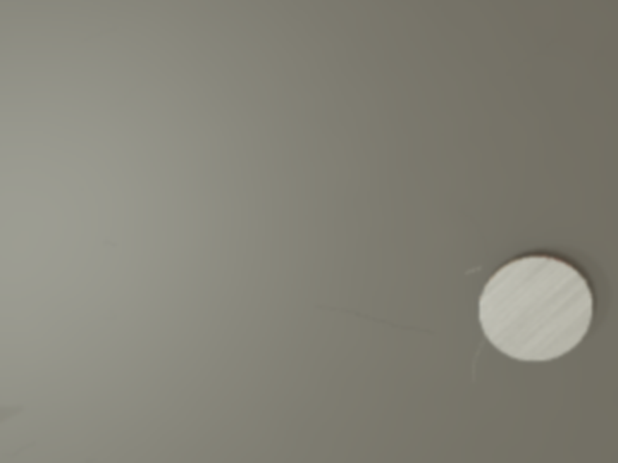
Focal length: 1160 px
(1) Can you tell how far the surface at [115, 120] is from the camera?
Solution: 210 mm
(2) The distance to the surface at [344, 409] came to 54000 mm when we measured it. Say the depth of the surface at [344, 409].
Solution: About 225 mm, going by the photo. Is 54000 mm a typo?
